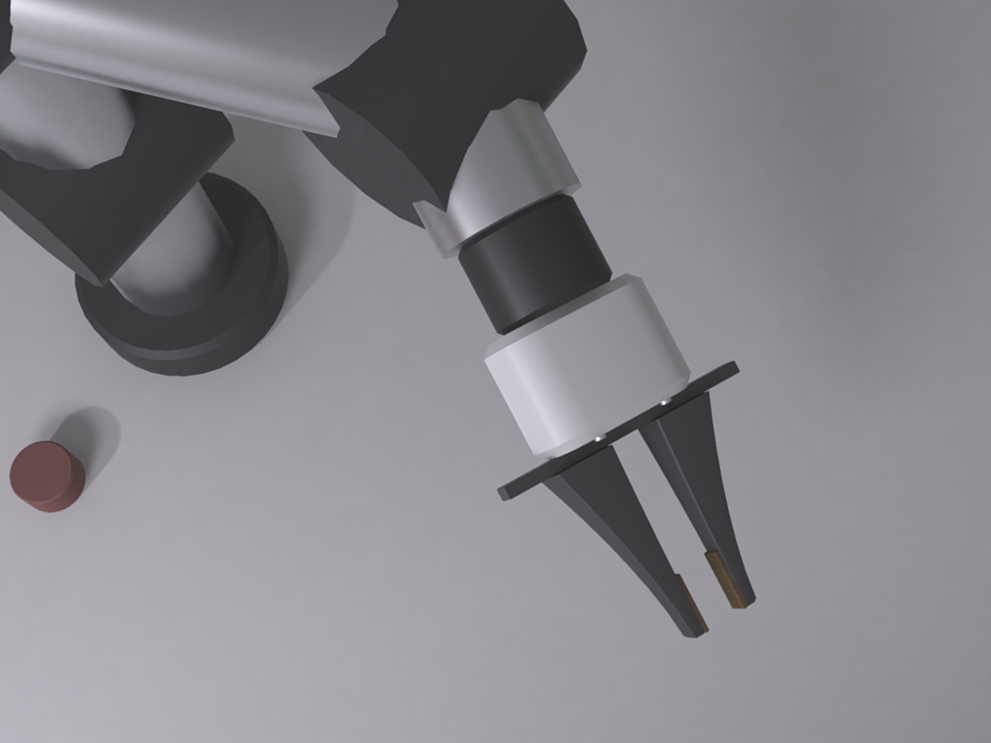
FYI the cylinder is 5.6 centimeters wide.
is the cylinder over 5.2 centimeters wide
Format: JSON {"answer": true}
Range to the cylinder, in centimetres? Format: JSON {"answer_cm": 110.1}
